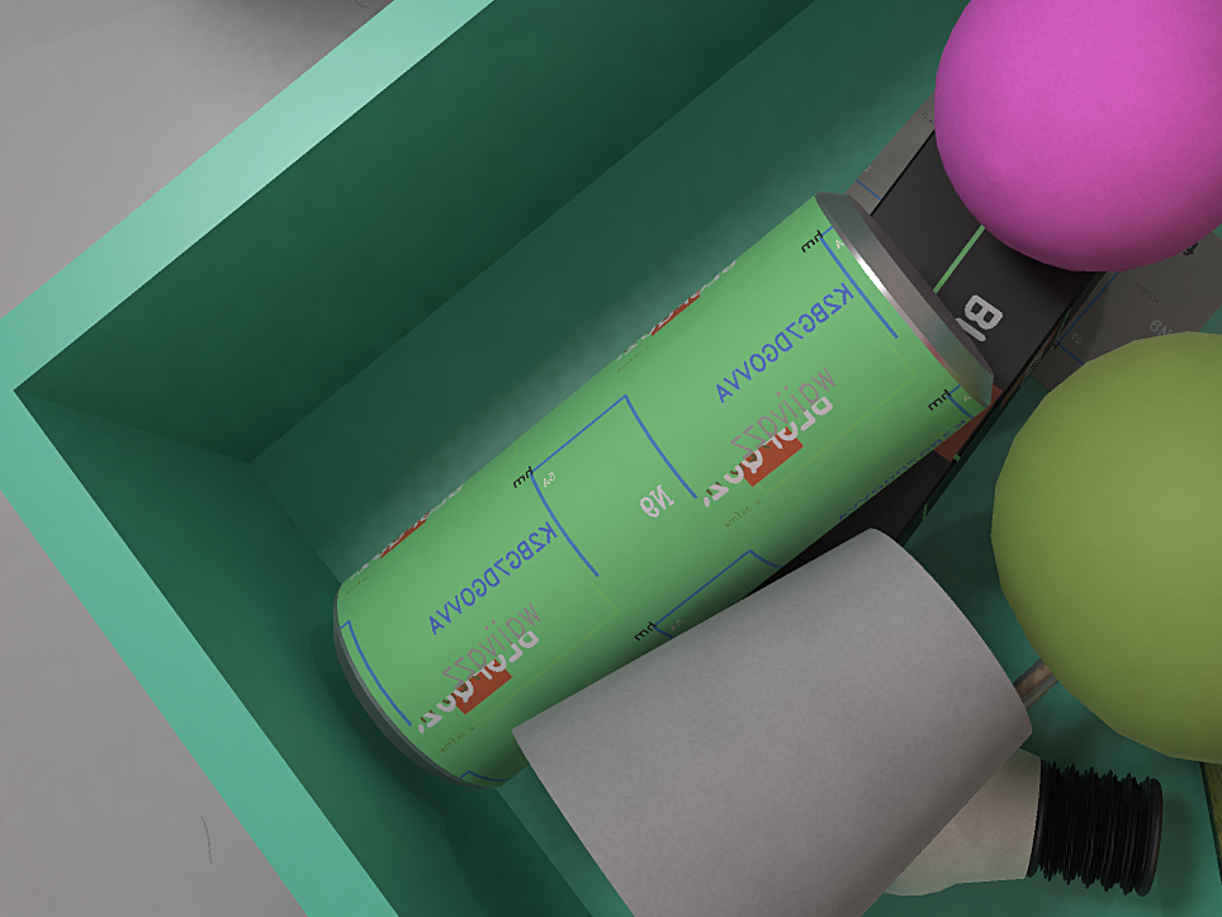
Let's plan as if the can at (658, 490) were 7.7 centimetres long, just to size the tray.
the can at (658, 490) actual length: 13.4 centimetres
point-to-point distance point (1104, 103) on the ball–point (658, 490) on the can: 10.8 centimetres
